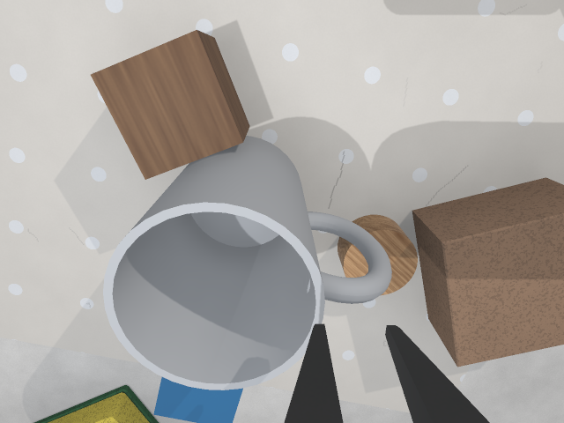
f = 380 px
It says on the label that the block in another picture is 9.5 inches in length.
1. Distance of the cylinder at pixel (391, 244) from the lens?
8.7 inches
